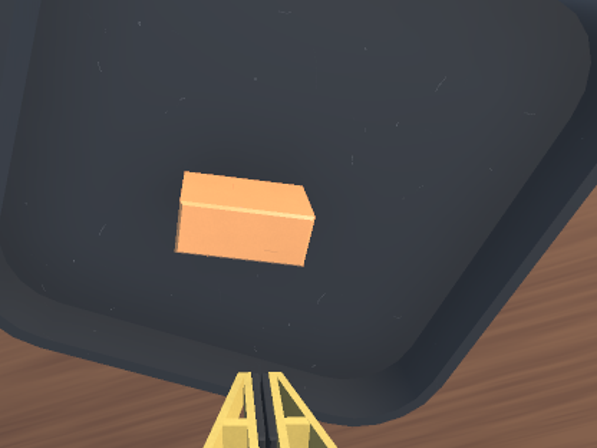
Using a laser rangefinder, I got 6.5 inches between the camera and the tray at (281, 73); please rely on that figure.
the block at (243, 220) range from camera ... 6.2 inches
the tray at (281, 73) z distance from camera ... 6.5 inches
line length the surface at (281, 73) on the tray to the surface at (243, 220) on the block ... 2 inches
